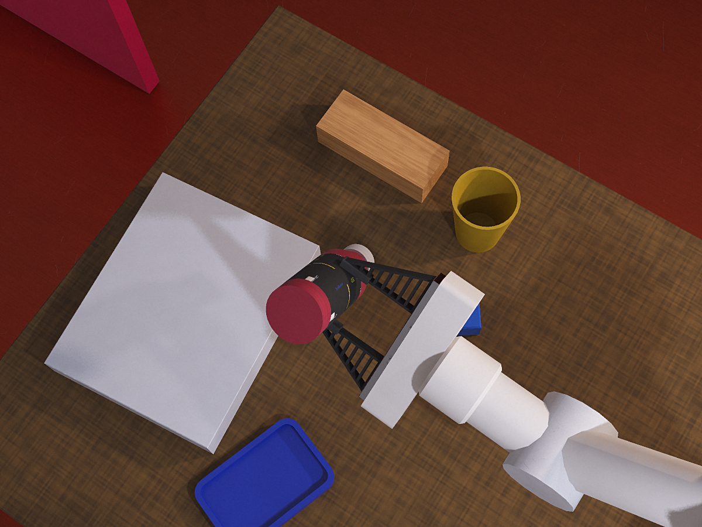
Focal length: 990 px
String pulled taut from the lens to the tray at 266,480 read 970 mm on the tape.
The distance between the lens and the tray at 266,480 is 970 mm.
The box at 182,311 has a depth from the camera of 996 mm.
